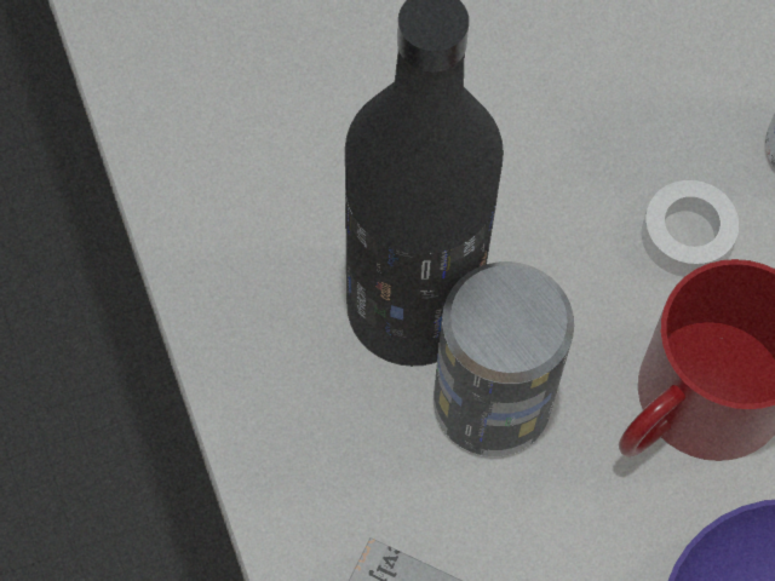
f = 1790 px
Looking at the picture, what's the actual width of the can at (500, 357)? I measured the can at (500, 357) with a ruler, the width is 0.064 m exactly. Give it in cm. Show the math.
True size ≈ 6.4 cm (given)
No estimate is needed, so the answer is 6.4 cm.
